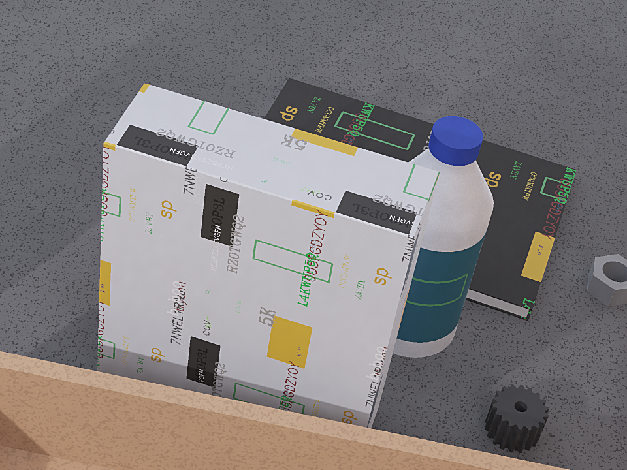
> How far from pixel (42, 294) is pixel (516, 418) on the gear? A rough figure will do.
31 centimetres
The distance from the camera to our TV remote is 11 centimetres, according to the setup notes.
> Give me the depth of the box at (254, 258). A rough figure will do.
71 centimetres
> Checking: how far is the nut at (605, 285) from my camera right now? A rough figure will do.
93 centimetres
